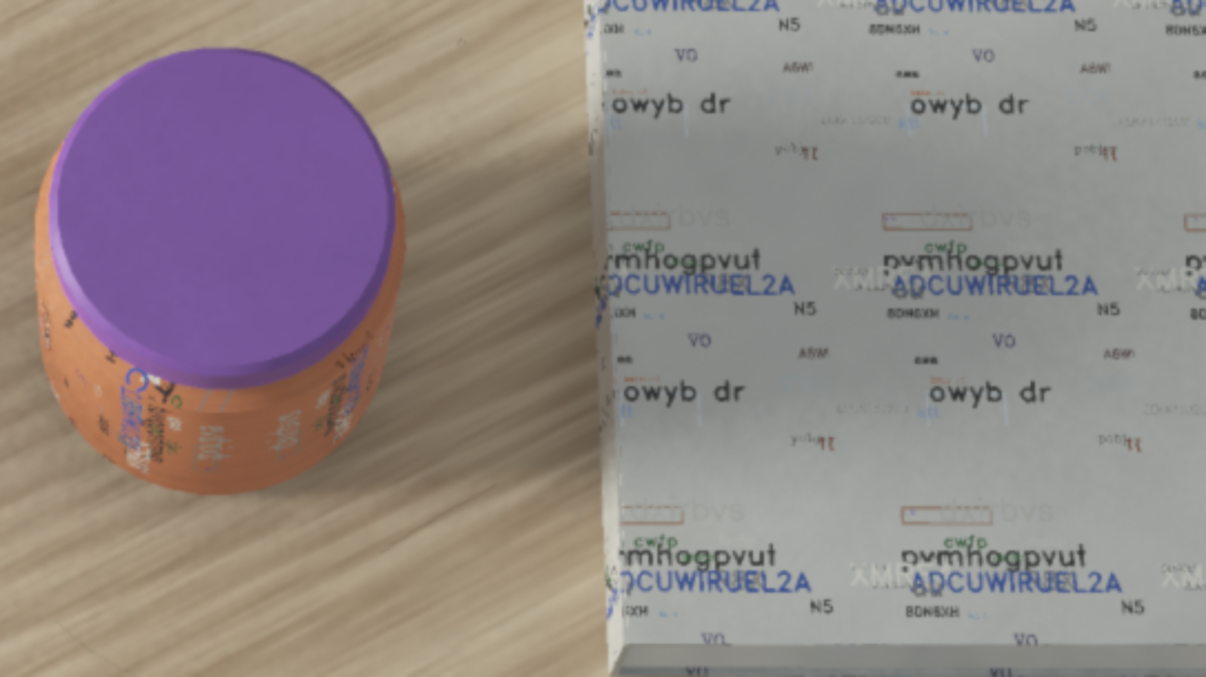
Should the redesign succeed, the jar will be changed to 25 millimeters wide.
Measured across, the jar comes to 86 millimeters.
